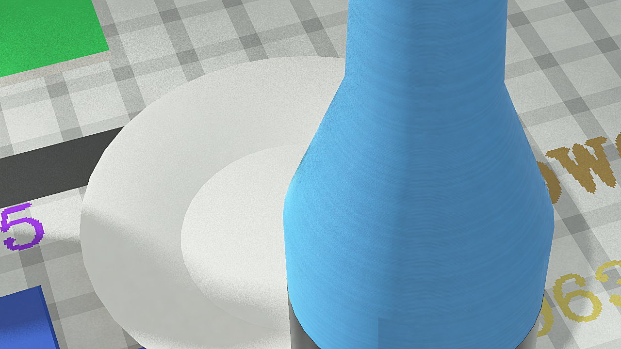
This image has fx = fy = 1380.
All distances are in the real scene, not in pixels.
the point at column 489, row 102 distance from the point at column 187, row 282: 216 mm
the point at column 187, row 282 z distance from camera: 461 mm
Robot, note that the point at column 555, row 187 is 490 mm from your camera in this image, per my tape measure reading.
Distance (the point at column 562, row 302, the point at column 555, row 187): 51 mm
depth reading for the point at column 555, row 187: 490 mm
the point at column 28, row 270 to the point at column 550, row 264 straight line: 178 mm
